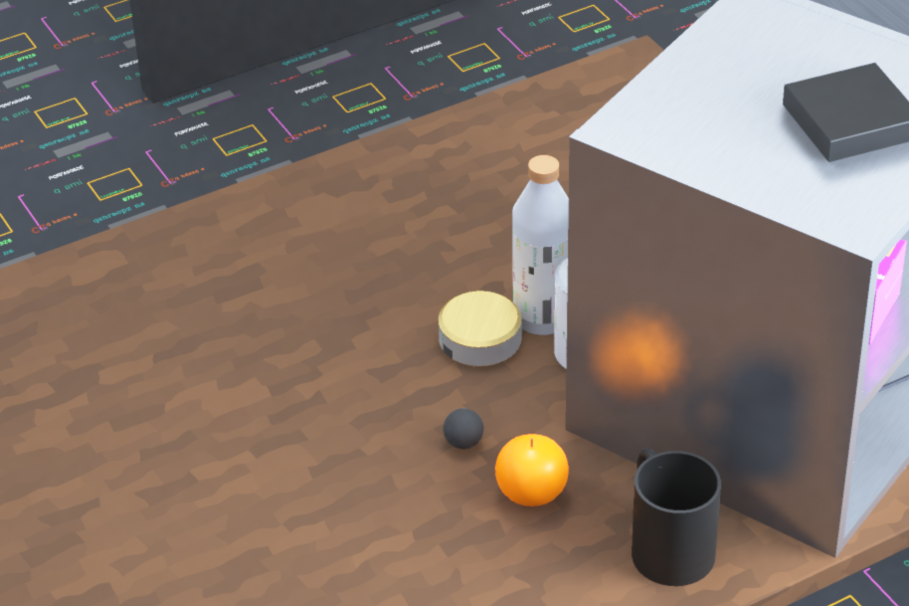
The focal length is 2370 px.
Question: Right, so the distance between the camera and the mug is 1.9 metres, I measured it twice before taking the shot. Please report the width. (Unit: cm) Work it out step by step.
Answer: Distance from the camera = 190.0 cm (given)
Opposite edges: (634, 515), (717, 521)
Span in pixels = sqrt((717 - 634)^2 + (521 - 515)^2) = 83 px
True span = distance from the camera * span in pixels / focal length = 190.0 * 83 / 2370 = 6.7 cm
